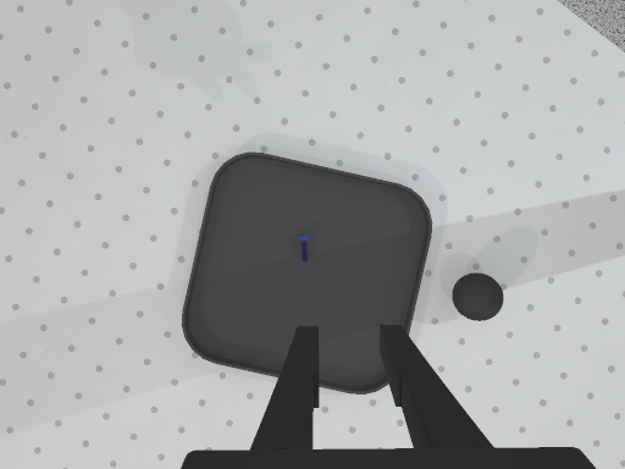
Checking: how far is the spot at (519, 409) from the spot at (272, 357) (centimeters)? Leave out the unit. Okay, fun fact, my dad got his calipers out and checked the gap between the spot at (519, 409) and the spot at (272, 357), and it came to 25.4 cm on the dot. 25.4
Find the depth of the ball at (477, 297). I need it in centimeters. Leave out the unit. 35.3
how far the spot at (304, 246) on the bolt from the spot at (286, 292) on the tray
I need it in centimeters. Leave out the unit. 5.1
